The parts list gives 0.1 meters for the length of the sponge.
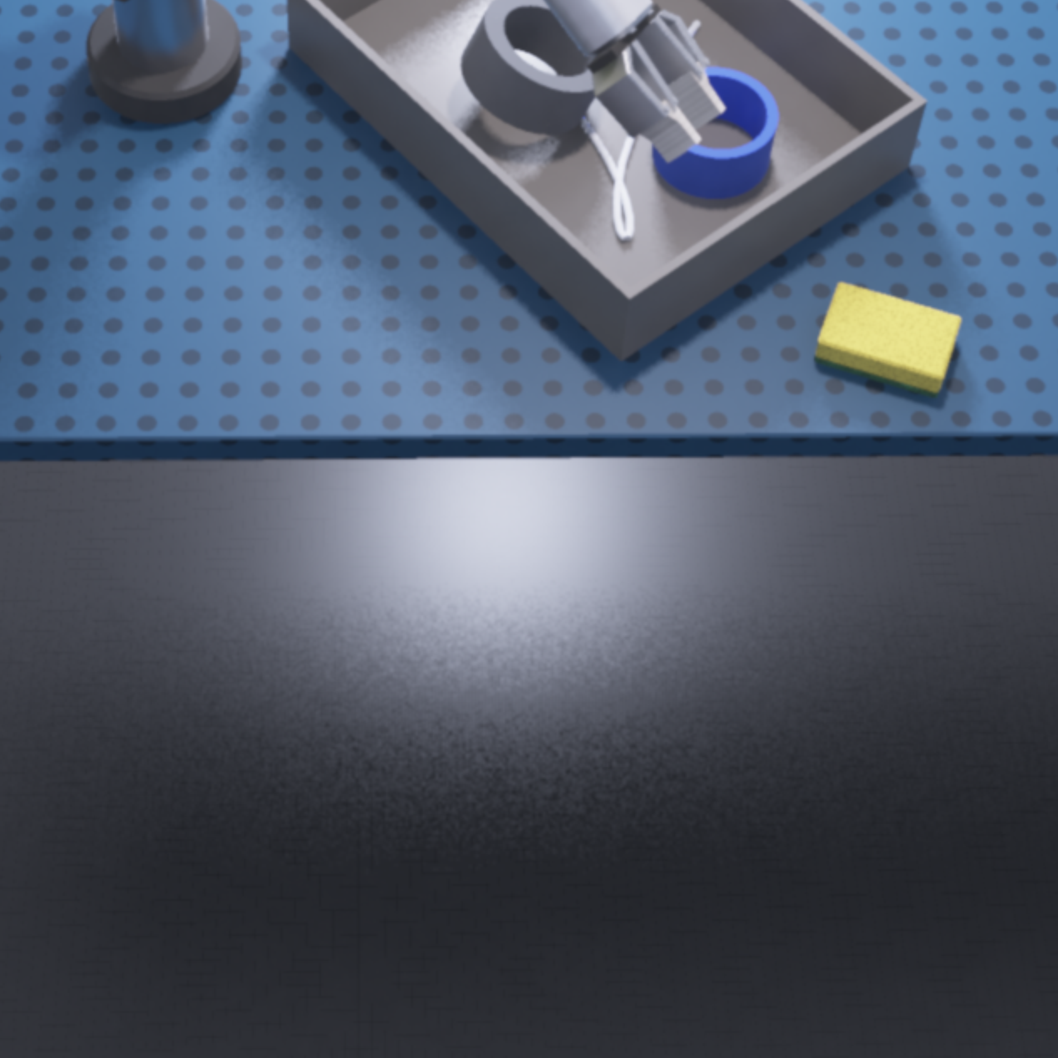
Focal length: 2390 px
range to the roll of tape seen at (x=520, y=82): 2 meters
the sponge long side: 0.1 meters
